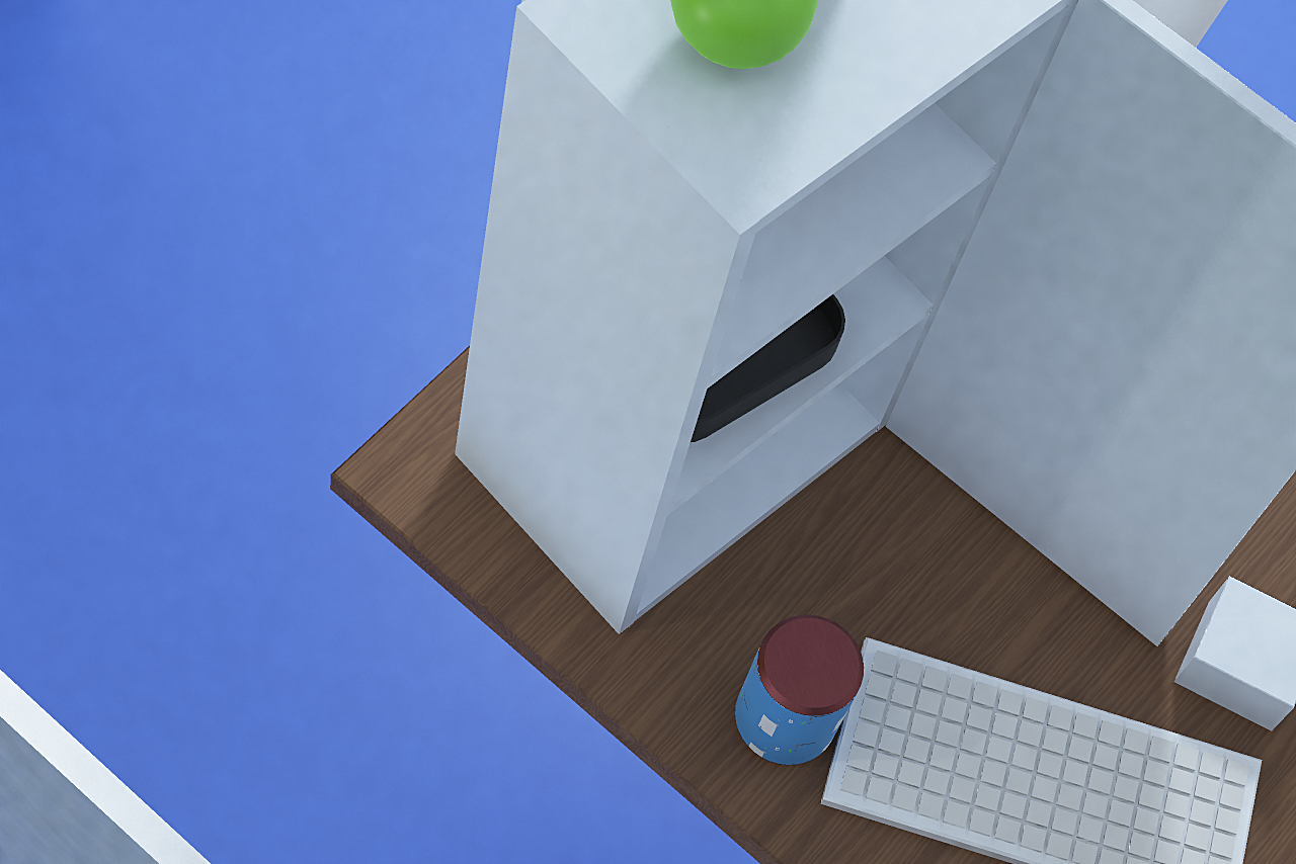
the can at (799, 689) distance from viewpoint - 1.86m.
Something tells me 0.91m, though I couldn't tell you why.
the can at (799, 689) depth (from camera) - 1.86m.
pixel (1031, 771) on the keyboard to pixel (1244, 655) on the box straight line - 0.18m.
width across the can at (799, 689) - 0.07m.
